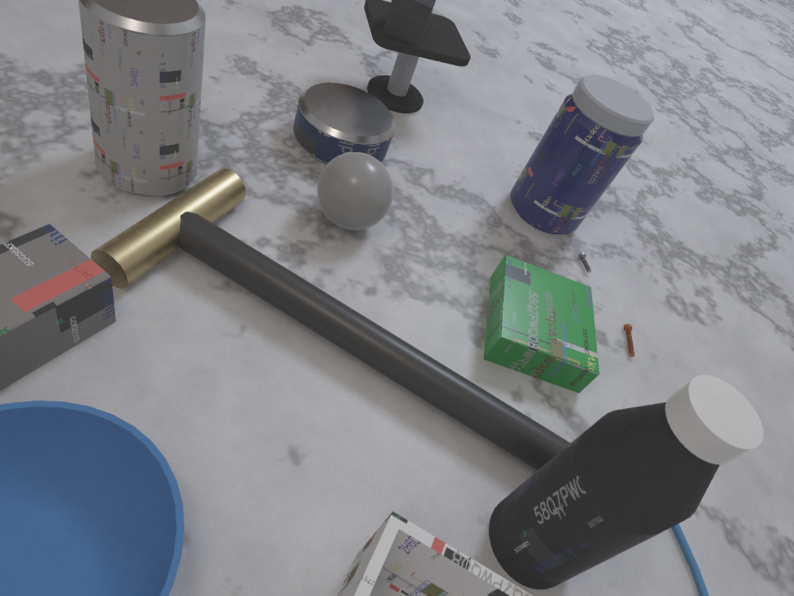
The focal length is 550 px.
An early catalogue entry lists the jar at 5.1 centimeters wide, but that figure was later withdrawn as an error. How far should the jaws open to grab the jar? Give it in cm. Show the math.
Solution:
Distance ≈ 45.8 cm
Opposite edges: (545, 133), (614, 179)
Size in the image = √((614 - 545)² + (179 - 133)²) = 83 px
Real size = distance · size in the image / focal length = 45.8 · 83 / 550 = 6.9 cm
